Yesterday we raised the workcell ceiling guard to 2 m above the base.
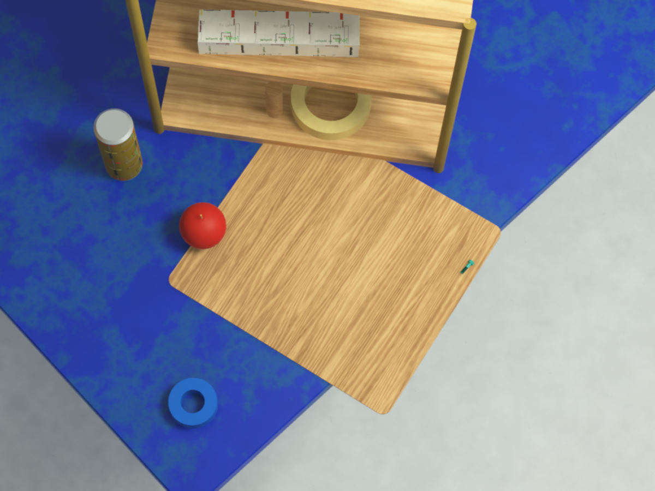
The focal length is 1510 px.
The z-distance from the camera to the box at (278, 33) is 1.93 m.
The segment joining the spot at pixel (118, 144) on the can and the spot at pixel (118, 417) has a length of 0.36 m.
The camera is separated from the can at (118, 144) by 2.01 m.
